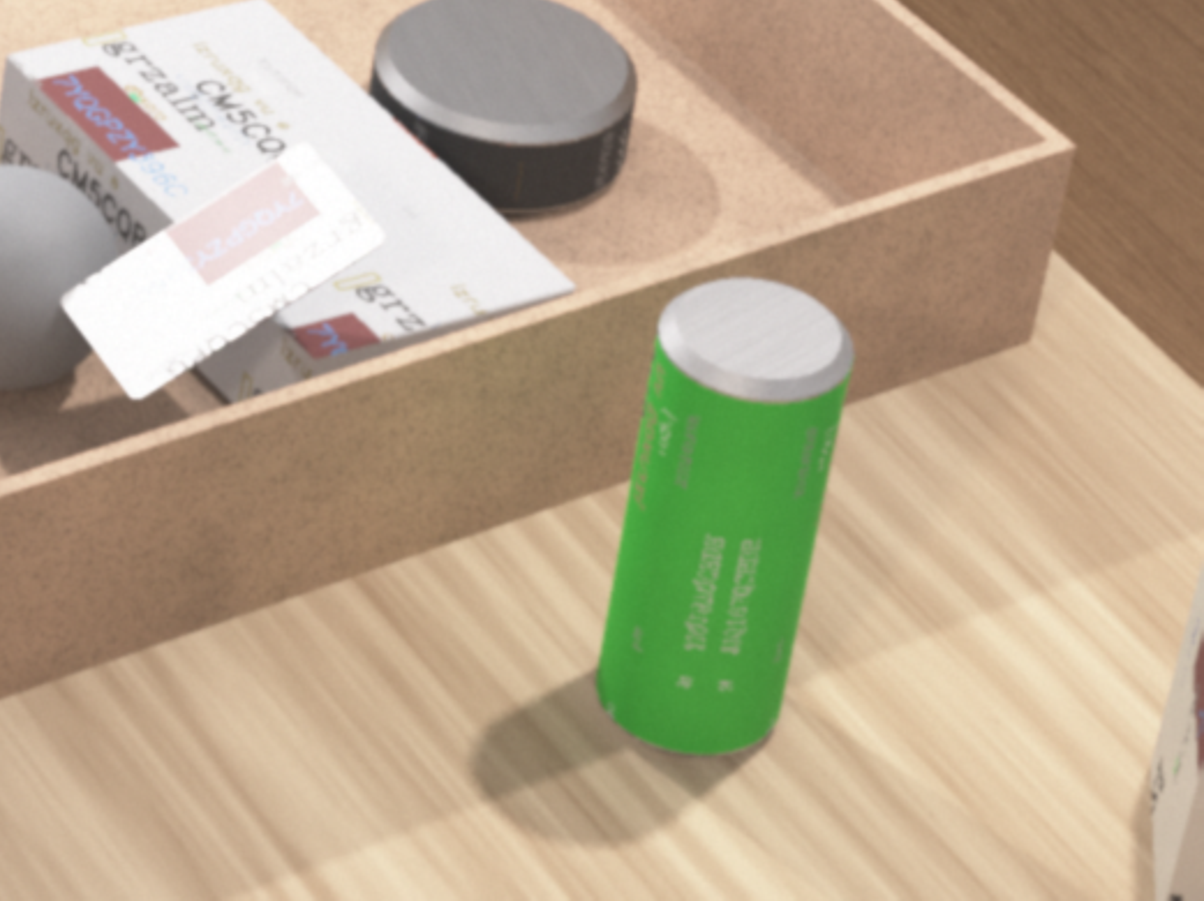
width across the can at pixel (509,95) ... 9 centimetres
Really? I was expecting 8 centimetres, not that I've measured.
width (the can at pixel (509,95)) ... 9 centimetres
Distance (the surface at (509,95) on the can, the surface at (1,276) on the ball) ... 21 centimetres
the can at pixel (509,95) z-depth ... 172 centimetres
